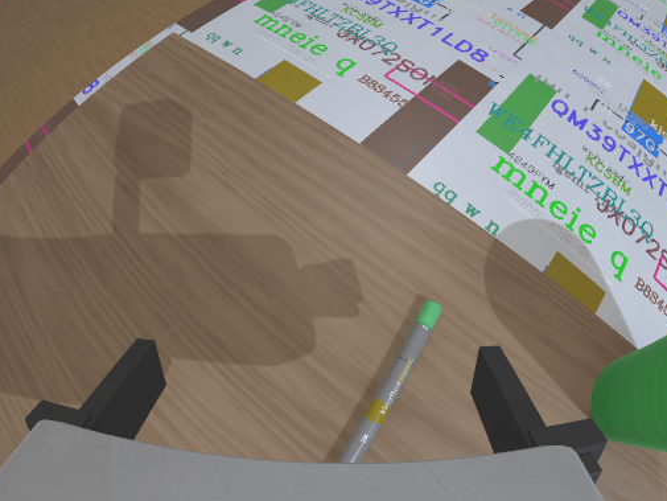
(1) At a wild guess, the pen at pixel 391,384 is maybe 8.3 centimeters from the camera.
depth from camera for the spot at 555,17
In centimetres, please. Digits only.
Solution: 27.7
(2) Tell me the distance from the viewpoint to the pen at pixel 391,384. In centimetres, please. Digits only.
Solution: 16.5
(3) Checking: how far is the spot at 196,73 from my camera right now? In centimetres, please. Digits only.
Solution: 25.6
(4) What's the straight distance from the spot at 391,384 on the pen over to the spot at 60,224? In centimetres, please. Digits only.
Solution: 22
